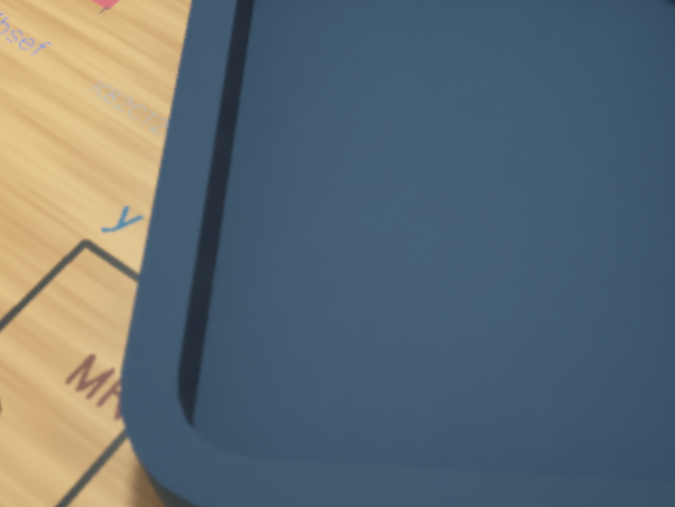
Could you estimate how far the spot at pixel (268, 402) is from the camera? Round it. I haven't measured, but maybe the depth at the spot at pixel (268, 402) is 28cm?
15cm.
